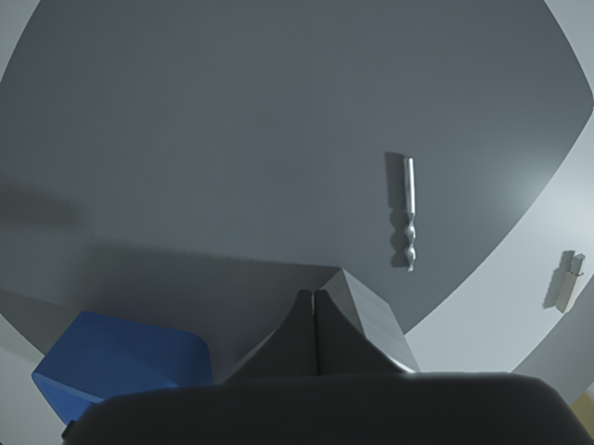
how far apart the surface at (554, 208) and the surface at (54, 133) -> 12.7 in.
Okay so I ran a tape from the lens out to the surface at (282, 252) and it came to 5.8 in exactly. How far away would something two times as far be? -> 11.6 in.
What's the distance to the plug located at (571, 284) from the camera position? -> 6.2 in.
